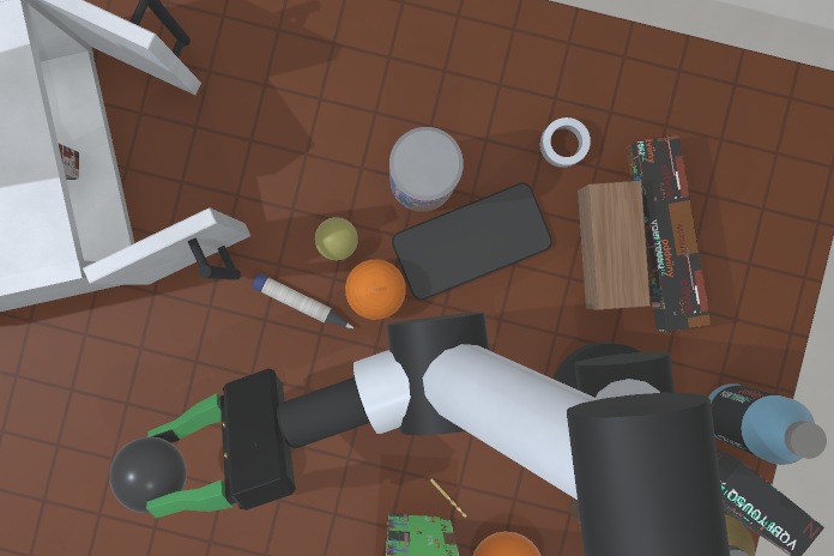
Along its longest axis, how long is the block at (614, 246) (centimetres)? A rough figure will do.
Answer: 12 cm
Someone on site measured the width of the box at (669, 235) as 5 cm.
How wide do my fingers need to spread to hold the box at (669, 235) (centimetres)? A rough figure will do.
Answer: 5 cm
